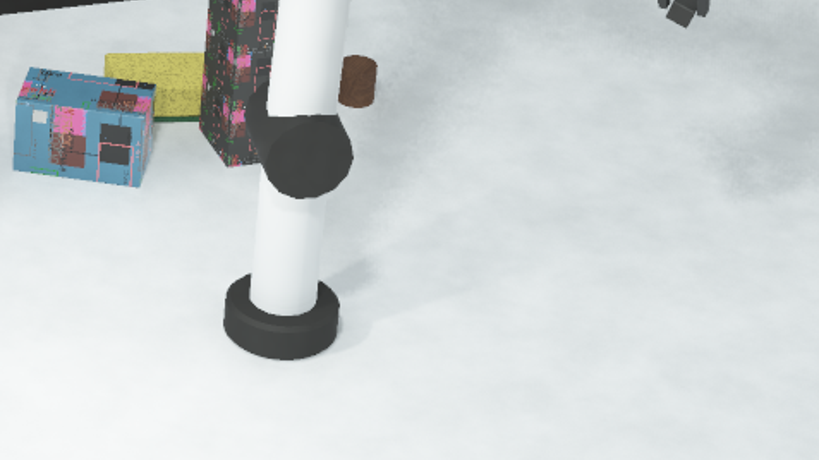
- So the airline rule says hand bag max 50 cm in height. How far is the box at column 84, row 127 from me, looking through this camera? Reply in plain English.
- Depth: 340 cm.
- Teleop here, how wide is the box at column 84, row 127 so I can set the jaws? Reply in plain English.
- Probably around 13 cm.
